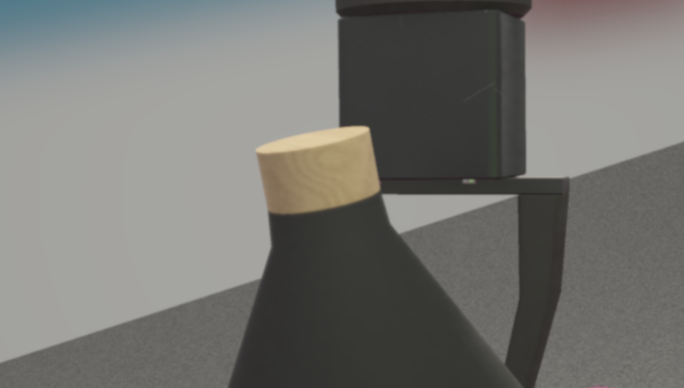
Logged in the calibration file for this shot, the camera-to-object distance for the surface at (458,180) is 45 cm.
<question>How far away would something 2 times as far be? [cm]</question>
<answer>90</answer>
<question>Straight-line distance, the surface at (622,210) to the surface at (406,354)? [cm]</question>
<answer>499.1</answer>
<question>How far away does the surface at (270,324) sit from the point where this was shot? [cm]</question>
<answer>32.2</answer>
